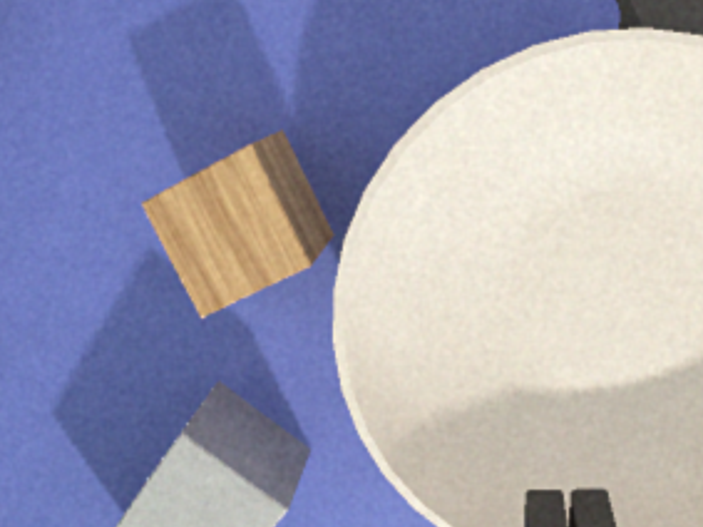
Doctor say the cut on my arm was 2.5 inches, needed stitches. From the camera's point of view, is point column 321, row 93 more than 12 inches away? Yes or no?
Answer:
No.
